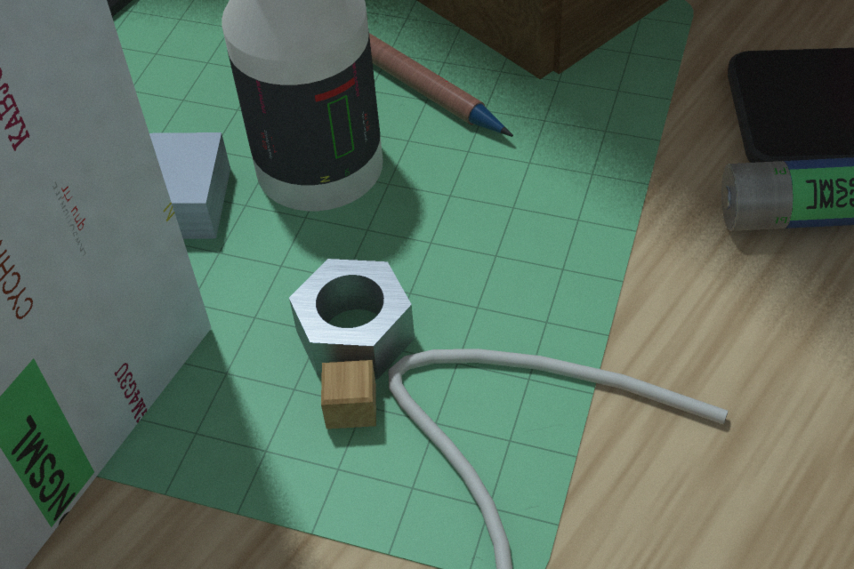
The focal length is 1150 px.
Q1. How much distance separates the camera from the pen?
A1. It's about 19.6 inches away.

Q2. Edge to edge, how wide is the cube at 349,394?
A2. Approximately 0.7 inches.

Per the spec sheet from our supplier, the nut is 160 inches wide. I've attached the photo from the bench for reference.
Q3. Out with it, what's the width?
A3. I think there's been a mix-up: it looks like 1.7 inches, not 160 inches.

